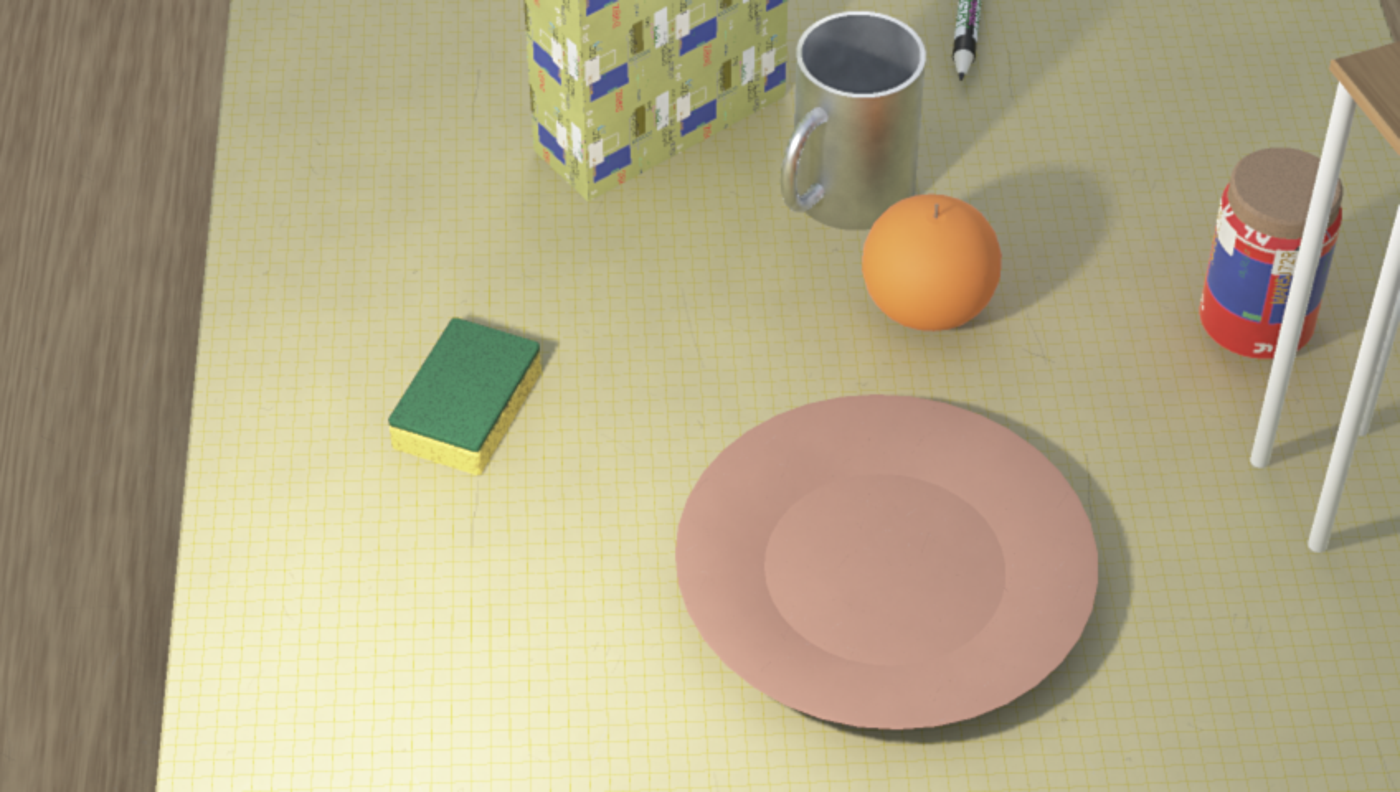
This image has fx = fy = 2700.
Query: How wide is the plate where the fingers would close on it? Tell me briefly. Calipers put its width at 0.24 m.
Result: 0.24 m wide.
